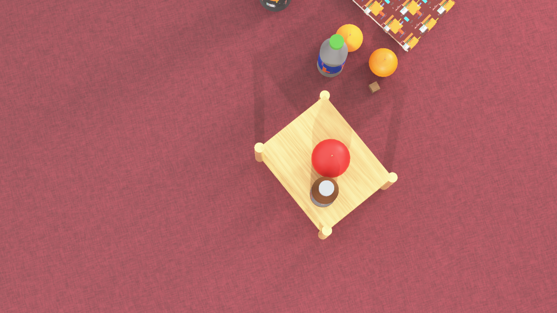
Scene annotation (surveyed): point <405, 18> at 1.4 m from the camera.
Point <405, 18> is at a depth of 1.4 m.
